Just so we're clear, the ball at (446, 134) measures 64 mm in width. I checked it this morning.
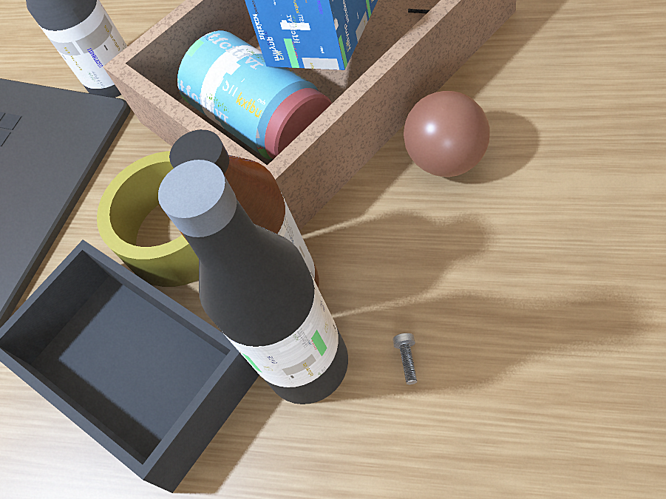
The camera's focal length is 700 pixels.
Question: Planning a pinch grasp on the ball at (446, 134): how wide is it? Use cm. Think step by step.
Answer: Physical span = 6.4 cm, as given
No estimate is needed, so the answer is 6.4 cm.
